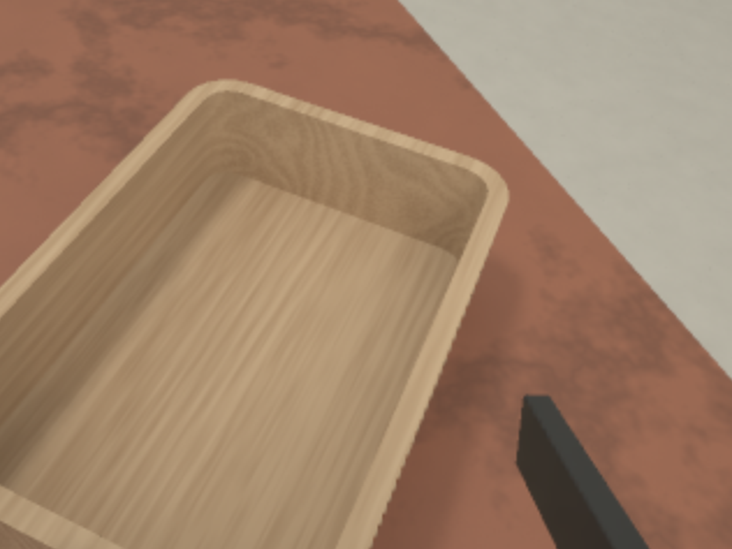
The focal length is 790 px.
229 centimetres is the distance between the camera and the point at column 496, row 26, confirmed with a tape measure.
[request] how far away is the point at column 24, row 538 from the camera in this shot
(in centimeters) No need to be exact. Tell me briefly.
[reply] 23 centimetres.
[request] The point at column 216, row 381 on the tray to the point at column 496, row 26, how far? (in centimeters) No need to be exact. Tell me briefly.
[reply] Straight line: 214 centimetres.
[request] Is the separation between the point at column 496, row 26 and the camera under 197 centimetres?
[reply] no
